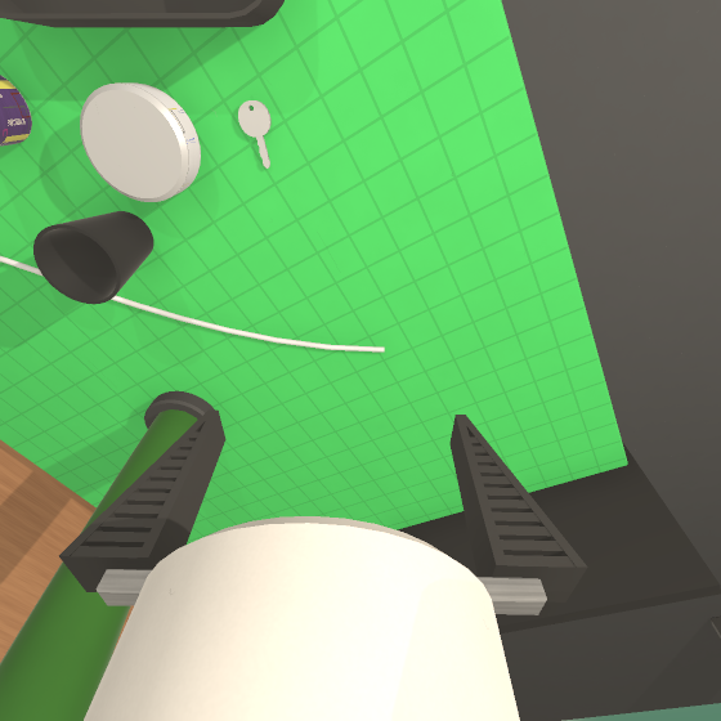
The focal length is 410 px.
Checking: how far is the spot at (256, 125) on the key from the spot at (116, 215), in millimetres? around 152 millimeters
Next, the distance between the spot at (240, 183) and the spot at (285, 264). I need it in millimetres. around 83 millimeters
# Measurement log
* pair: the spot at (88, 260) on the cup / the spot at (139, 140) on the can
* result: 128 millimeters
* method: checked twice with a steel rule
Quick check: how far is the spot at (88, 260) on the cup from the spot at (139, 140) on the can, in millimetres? 128 millimeters
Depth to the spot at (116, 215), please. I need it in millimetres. around 376 millimeters
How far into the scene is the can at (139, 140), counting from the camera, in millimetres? around 328 millimeters
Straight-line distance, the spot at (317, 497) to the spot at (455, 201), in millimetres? around 468 millimeters
